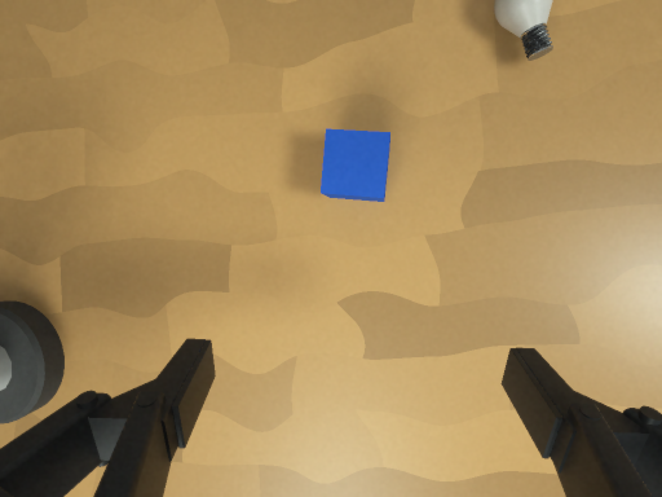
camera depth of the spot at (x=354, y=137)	21.2cm
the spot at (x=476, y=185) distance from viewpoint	23.9cm
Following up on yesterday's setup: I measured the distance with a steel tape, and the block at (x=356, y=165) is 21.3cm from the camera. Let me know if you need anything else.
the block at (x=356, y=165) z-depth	21.3cm
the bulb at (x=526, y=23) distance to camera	20.9cm
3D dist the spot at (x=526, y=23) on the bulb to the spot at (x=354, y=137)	11.3cm
